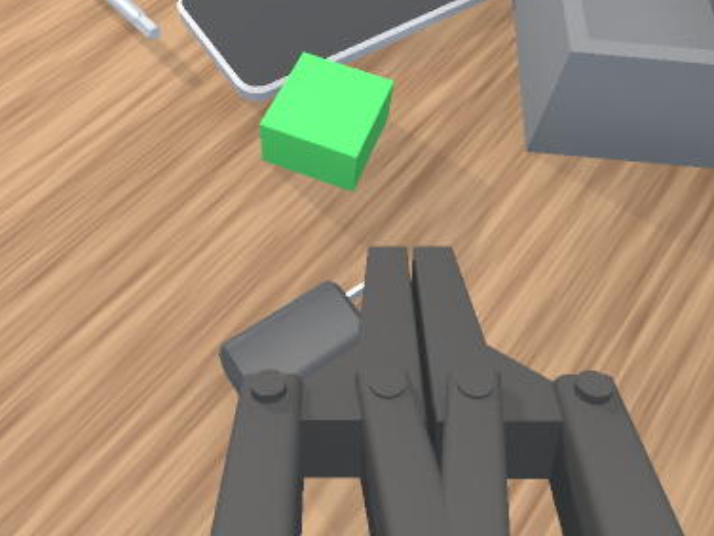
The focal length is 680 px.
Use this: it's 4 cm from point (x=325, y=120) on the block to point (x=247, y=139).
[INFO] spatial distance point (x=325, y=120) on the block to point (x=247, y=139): 4 cm
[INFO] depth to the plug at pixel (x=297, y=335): 21 cm
